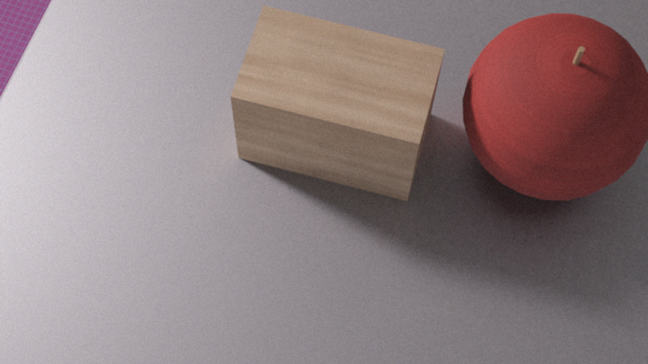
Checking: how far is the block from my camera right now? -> About 44.9cm.
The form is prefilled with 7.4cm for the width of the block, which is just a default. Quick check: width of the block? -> Maybe 8.1cm.
